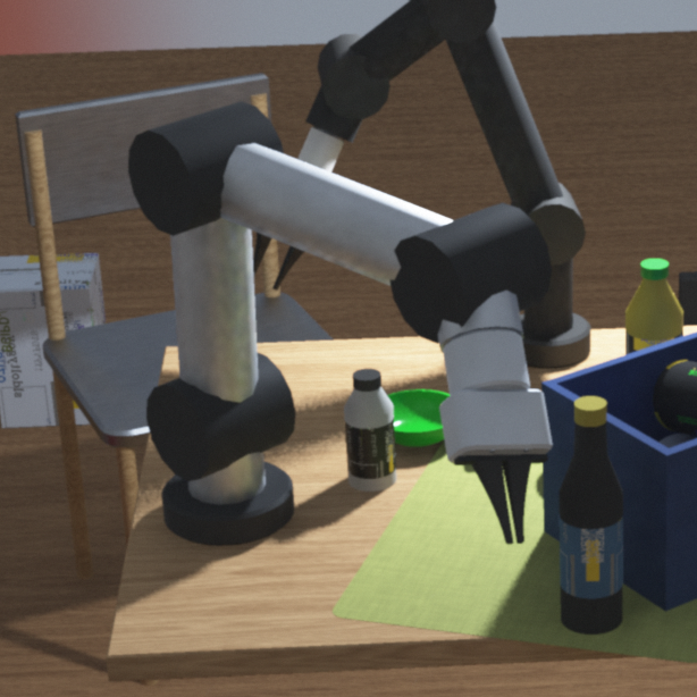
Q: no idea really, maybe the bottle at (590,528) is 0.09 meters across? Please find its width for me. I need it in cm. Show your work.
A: Depth ~ 219.0 cm
Endpoints: (560, 515), (622, 515)
Size in pixels = 622 - 560 = 62 px
Focal length ~ 2350 px
Physical size = depth * size in pixels / focal length = 219.0 * 62 / 2350 = 5.8 cm
